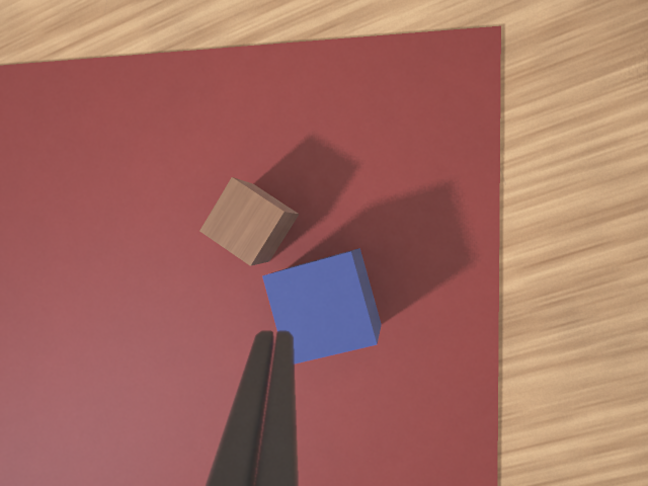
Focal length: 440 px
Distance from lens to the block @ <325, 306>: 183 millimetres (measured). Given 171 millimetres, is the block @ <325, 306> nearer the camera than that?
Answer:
no
